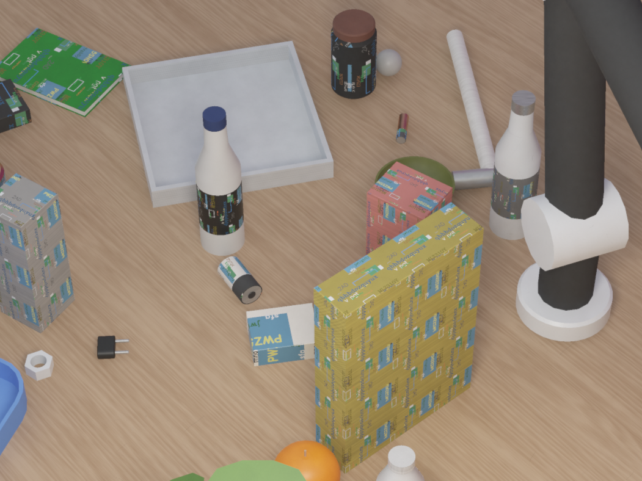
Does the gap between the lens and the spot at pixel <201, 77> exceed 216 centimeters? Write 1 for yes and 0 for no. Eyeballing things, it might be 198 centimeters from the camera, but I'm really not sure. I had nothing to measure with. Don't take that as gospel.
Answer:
1
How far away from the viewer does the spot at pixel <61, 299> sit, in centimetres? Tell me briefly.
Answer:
Close to 232 centimeters.
